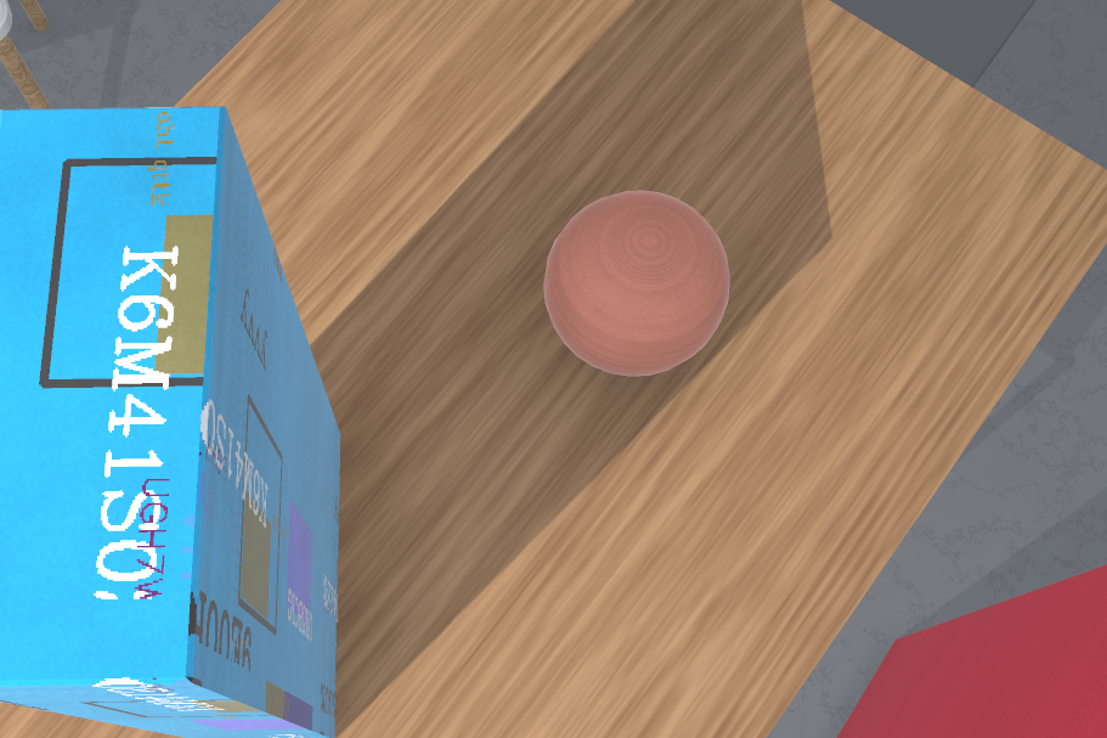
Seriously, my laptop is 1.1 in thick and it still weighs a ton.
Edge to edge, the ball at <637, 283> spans 2.1 in.
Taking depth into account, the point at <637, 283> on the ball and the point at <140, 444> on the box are 7.2 in apart.
